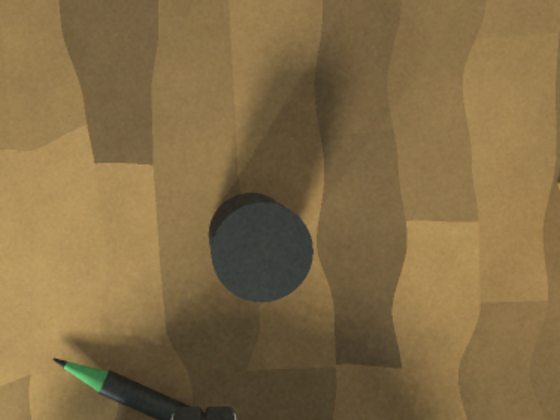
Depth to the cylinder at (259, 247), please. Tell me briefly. 15.3 centimeters, roughly.
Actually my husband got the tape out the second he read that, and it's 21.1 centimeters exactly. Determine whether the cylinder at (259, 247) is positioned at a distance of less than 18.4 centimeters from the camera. nope
